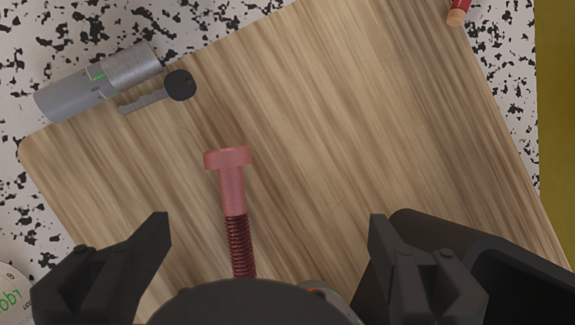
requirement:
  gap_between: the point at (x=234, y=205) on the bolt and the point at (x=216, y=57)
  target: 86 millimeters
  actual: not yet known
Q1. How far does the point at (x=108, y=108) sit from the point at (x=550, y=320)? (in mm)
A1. They're about 352 millimeters apart.

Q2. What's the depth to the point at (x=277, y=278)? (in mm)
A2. It's 249 millimeters away.

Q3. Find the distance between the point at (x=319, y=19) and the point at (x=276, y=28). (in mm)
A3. My estimate is 31 millimeters.

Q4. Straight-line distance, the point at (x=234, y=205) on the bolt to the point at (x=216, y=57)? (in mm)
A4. Straight line: 98 millimeters.

